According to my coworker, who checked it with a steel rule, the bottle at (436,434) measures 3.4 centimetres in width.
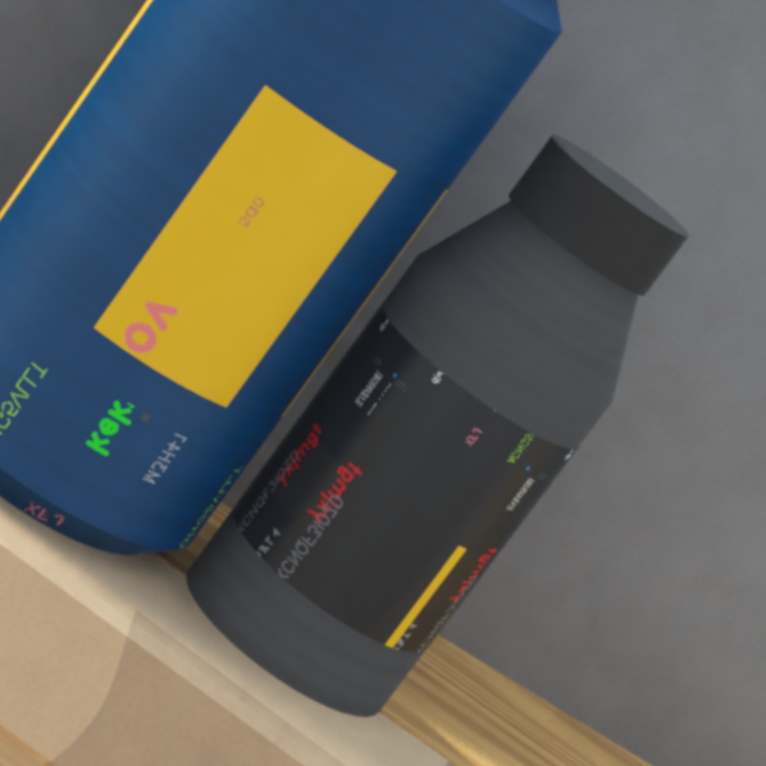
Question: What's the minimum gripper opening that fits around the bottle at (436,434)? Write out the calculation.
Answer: Real size: about 3.4 cm (as stated)
No estimate is needed, so the answer is 3.4 cm.
